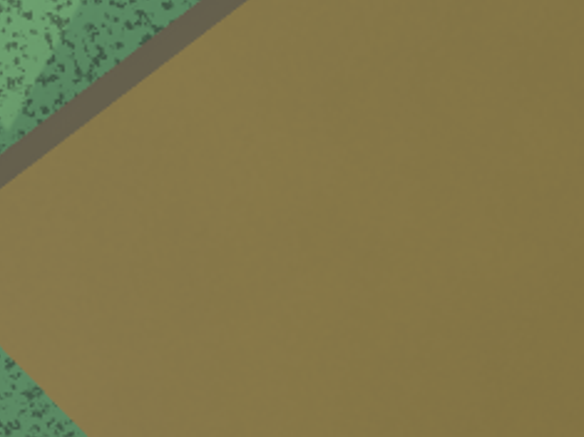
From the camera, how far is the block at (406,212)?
About 12.8cm
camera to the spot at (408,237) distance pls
About 12.9cm
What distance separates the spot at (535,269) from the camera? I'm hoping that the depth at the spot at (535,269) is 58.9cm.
About 12.9cm
